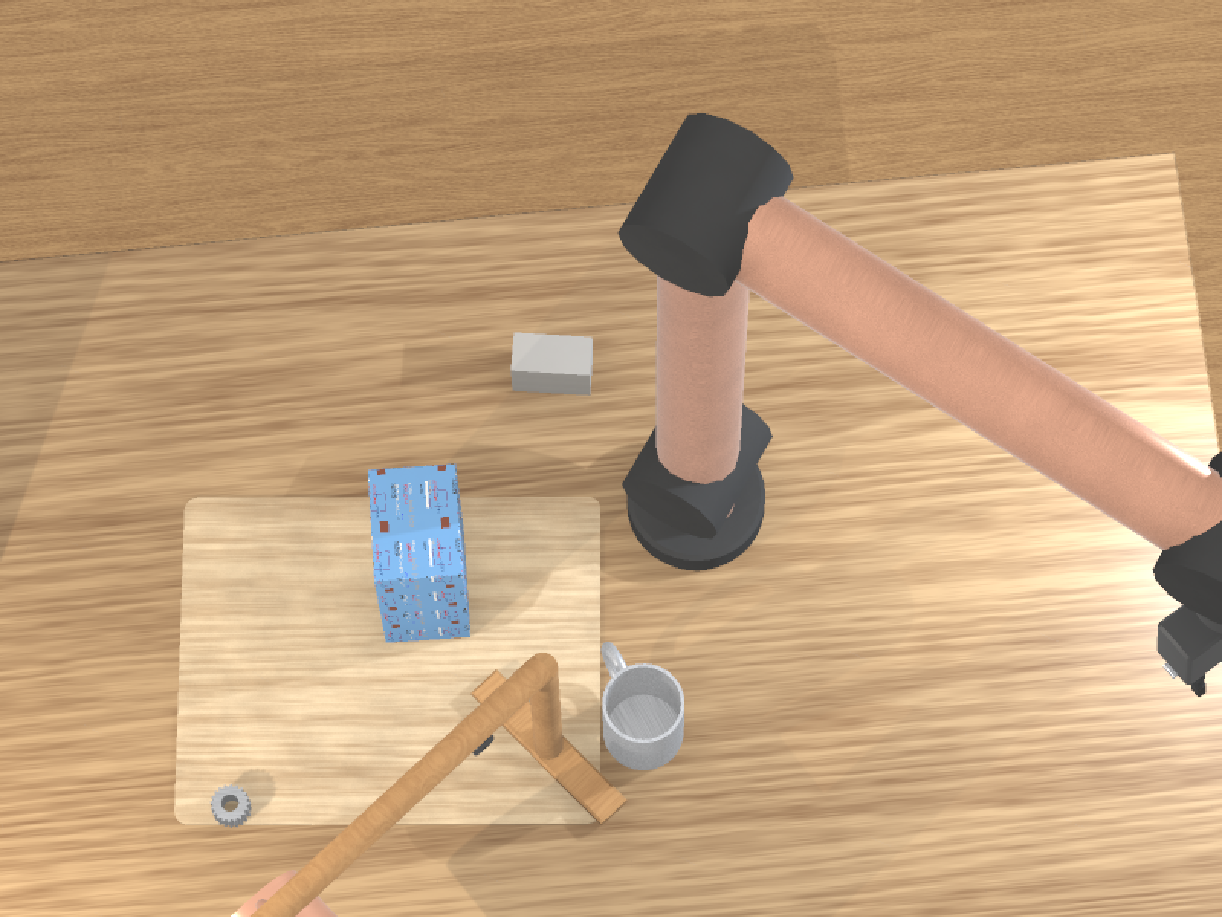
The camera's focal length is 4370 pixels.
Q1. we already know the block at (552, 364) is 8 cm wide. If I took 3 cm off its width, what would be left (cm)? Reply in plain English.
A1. Going by the figure you gave, it's 5 cm.

